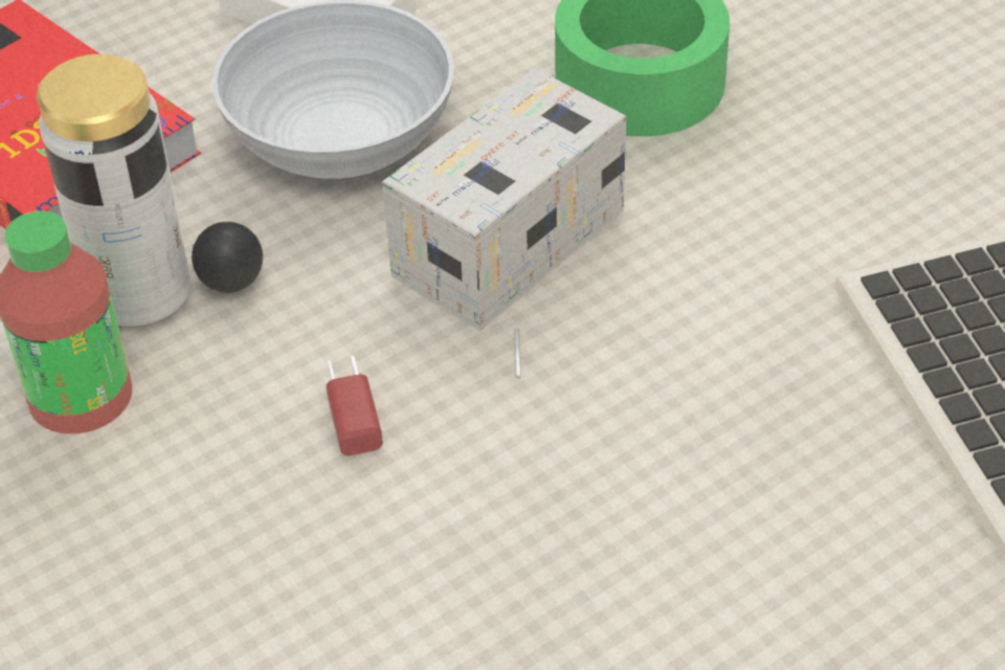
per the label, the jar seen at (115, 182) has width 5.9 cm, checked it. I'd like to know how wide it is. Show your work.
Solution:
True size = 5.9 cm, as given
No estimate is needed, so the answer is 5.9 cm.
